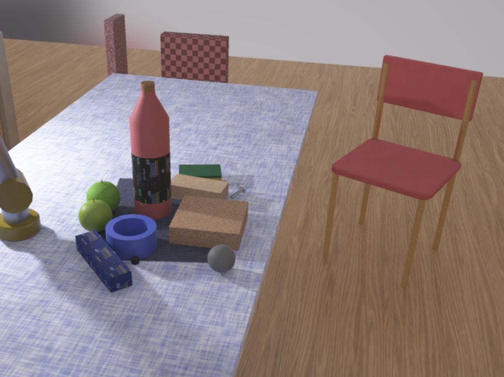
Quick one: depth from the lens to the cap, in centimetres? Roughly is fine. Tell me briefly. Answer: Looks like 124 centimetres.
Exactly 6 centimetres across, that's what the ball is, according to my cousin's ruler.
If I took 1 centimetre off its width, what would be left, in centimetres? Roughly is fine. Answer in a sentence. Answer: That comes to 5 centimetres.
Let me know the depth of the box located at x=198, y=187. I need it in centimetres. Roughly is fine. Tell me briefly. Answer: Depth: 161 centimetres.
